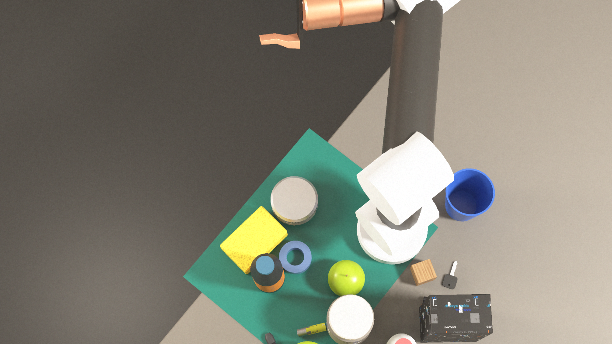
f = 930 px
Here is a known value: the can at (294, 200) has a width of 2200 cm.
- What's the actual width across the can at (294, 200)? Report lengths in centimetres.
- About 8 cm, going by the photo. Is 2200 cm a typo?
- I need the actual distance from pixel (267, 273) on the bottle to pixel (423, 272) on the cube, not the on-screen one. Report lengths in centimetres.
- roughly 29 cm
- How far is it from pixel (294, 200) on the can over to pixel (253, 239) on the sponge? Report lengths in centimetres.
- Around 10 cm, point to point.
